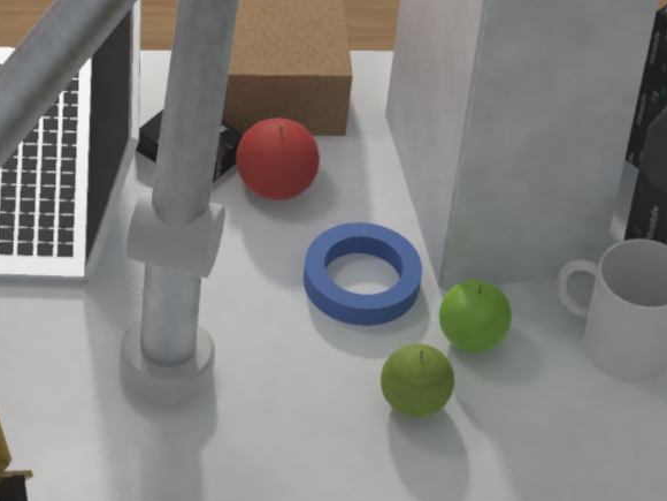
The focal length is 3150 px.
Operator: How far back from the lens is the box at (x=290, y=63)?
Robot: about 10.2ft
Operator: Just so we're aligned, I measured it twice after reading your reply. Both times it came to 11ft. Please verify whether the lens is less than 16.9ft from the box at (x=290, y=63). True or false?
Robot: true
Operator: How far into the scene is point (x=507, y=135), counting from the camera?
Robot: about 10.2ft
